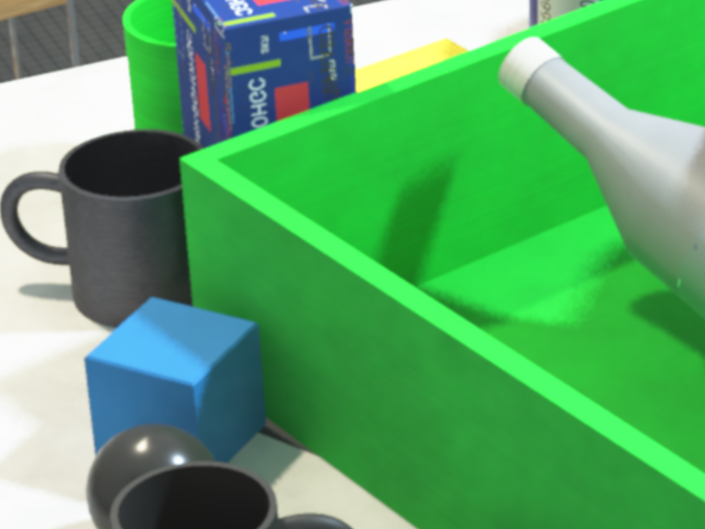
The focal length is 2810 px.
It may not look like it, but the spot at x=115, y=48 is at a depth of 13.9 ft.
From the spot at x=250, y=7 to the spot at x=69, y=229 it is 0.6 ft.
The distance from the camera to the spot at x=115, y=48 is 13.9 ft.
